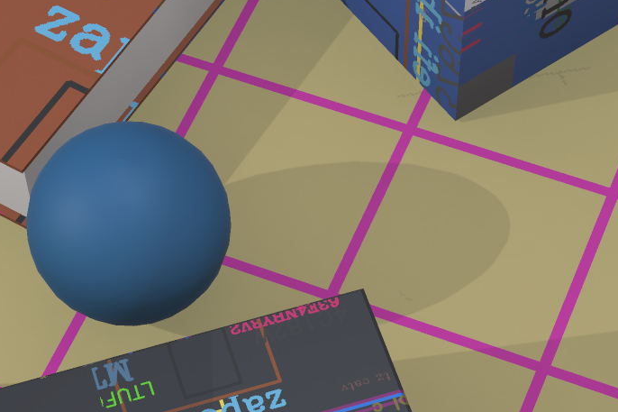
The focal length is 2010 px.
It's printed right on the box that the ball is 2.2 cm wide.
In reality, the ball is 2.2 cm wide.
